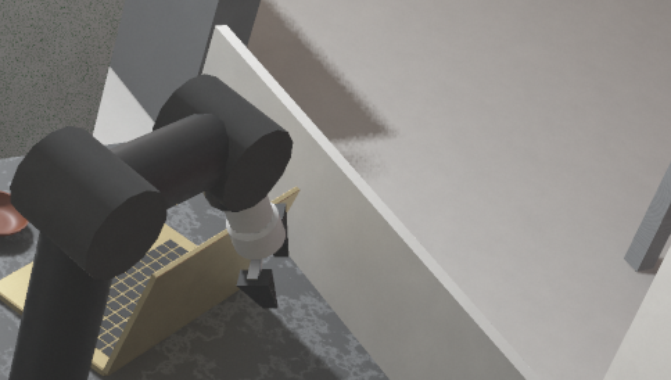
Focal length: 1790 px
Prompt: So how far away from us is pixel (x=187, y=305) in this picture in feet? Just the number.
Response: 7.8

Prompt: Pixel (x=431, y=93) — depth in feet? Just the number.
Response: 16.4

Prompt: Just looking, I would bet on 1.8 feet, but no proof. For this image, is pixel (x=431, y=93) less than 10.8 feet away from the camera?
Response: No

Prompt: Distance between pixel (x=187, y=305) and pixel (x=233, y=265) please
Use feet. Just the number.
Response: 0.3

